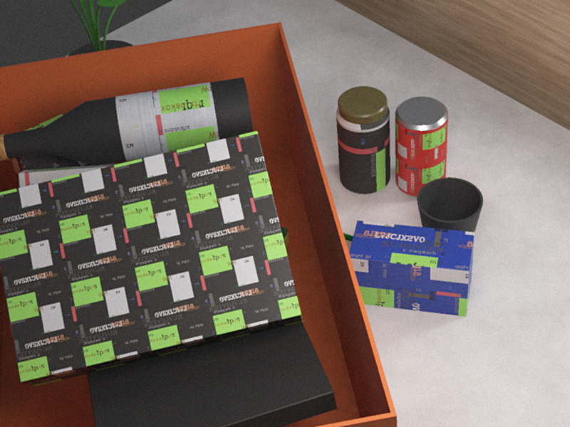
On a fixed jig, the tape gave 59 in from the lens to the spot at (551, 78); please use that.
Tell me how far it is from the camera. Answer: 59 in
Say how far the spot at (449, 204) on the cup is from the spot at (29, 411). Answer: 21.3 in
